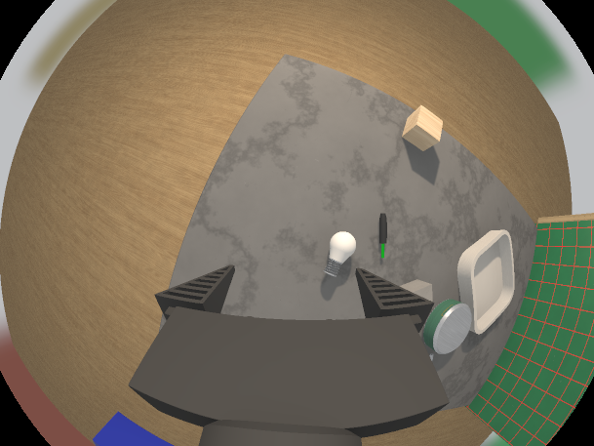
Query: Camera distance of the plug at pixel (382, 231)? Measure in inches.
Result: Looks like 9.3 inches.
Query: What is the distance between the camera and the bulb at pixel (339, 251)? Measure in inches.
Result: It's about 8.5 inches away.
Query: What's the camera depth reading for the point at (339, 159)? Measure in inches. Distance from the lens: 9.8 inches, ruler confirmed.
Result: The camera is 9.8 inches from the point at (339, 159).
